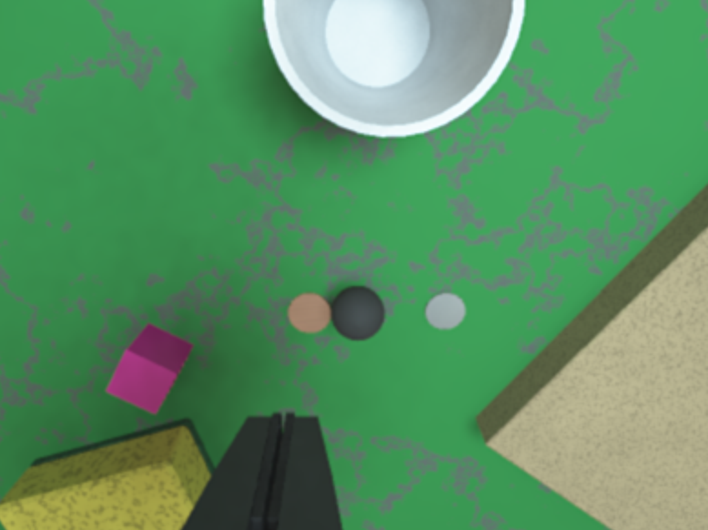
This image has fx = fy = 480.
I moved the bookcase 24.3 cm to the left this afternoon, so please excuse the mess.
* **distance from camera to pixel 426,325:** 26.2 cm
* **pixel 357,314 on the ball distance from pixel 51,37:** 19 cm
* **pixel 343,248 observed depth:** 24.5 cm
